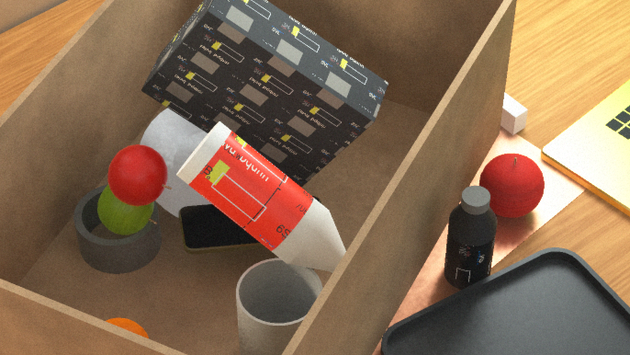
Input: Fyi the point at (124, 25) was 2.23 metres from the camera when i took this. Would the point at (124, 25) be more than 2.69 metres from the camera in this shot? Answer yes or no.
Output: No.
